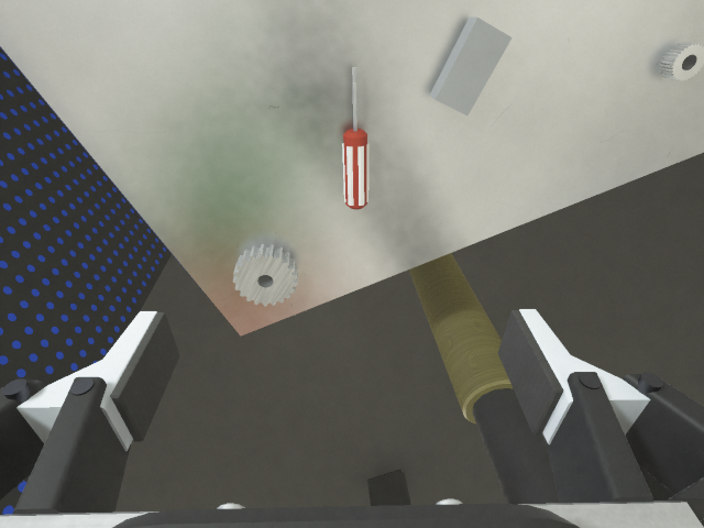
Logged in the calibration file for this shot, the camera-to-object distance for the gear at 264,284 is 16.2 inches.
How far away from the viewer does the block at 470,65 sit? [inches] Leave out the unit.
12.2
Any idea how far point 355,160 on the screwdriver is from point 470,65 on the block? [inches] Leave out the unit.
4.6
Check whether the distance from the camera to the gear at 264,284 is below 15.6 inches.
No
